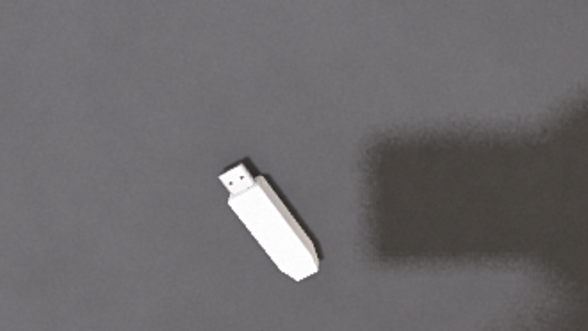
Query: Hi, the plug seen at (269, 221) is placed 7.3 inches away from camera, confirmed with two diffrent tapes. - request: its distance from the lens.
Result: 7.3 inches
